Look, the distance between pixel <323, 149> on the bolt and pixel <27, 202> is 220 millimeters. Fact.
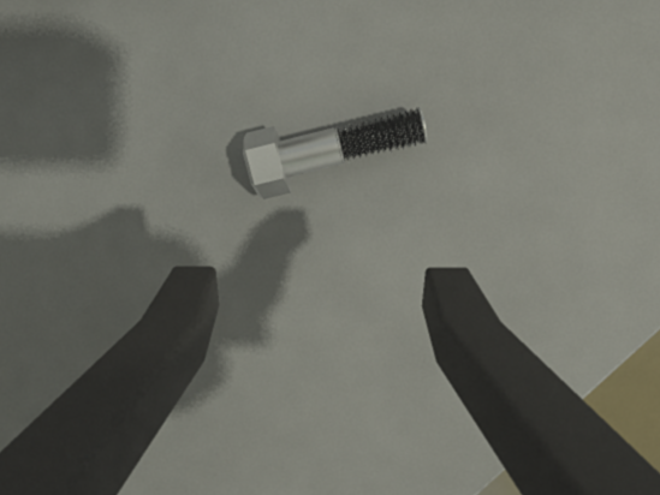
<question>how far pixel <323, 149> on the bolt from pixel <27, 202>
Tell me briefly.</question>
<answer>I get 220 millimeters.</answer>
